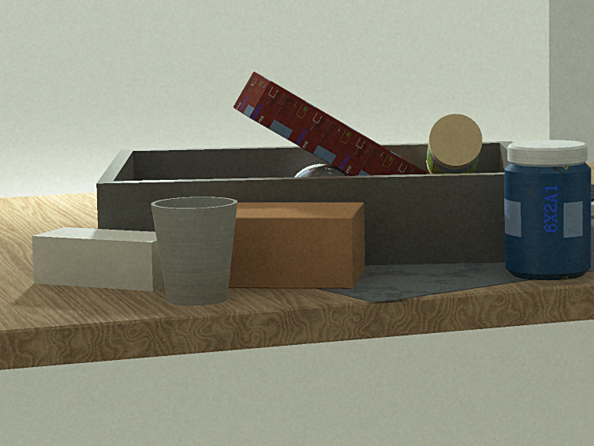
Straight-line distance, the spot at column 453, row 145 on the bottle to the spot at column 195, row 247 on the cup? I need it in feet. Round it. Estimated: 1 ft.
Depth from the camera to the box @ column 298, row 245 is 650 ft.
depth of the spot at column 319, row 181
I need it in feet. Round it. Approximately 5 ft.
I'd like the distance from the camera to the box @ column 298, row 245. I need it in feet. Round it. 650 ft can't be right. It looks like about 5 ft.
